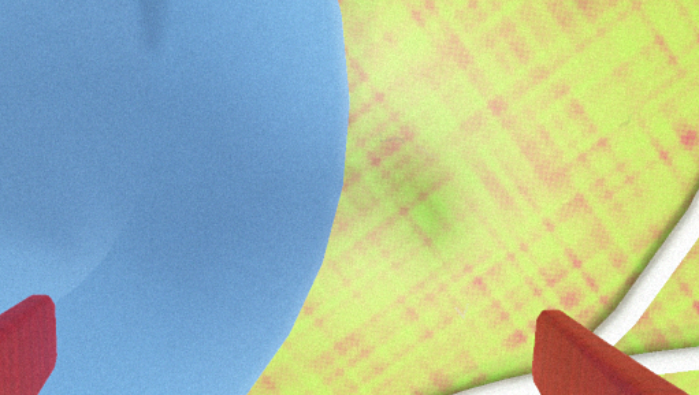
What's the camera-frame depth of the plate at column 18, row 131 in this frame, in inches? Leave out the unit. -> 6.9
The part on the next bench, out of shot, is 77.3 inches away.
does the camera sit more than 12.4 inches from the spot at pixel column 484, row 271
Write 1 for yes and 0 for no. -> 0
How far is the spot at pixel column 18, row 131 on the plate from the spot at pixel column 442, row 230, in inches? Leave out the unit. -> 4.5
